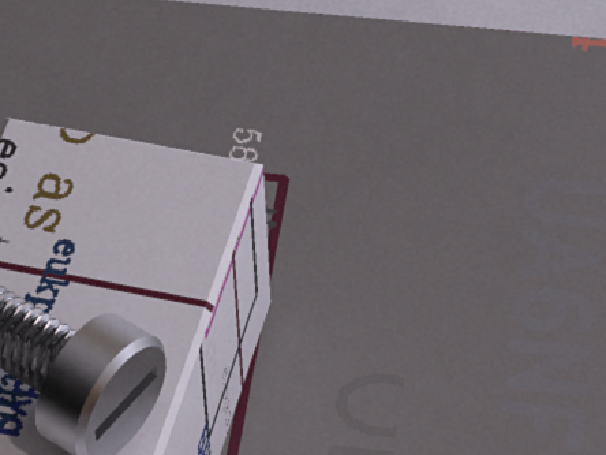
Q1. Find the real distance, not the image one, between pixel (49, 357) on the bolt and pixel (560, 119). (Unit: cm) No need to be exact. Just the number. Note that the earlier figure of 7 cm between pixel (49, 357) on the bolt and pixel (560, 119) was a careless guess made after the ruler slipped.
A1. 10

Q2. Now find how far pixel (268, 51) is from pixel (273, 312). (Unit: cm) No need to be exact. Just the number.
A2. 4

